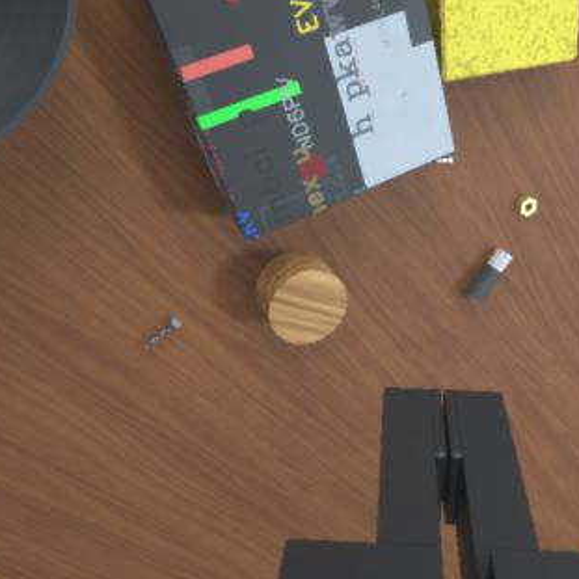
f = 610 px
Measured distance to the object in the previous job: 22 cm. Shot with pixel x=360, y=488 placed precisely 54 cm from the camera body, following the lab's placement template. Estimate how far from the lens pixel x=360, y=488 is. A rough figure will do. 54 cm.
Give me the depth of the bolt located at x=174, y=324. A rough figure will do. 41 cm.
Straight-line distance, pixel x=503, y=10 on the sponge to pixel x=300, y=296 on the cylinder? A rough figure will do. 22 cm.
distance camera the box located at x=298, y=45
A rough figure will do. 32 cm.
